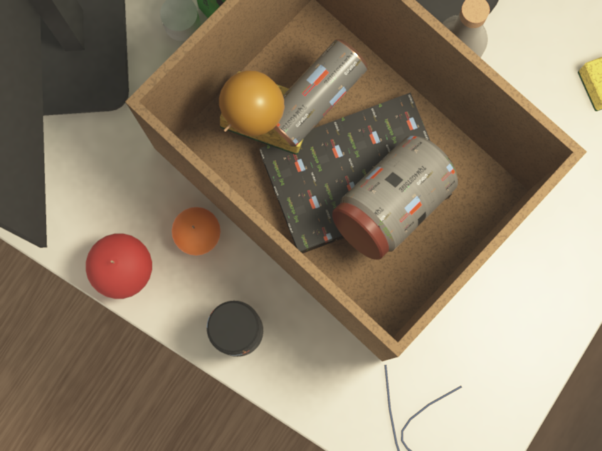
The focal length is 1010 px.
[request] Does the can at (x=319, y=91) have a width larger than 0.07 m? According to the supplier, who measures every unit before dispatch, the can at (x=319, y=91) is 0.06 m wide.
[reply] Nope.
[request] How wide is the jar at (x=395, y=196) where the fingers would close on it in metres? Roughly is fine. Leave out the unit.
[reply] 0.1
